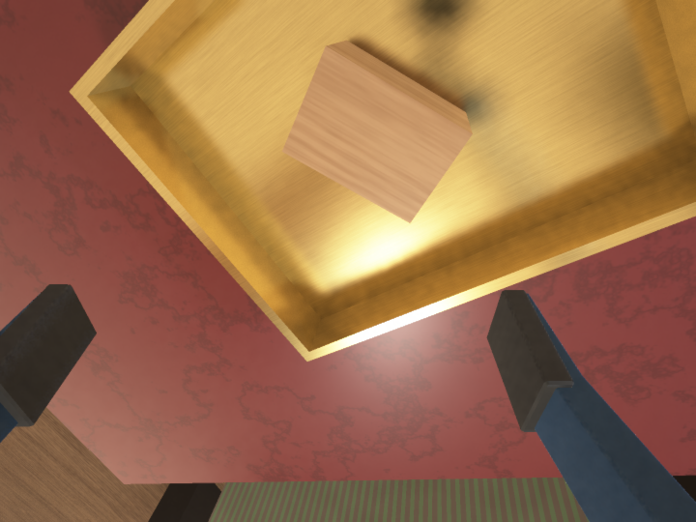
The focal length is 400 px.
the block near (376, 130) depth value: 6.6 inches
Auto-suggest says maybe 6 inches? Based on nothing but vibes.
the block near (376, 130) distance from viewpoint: 6.6 inches
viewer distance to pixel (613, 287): 9.2 inches
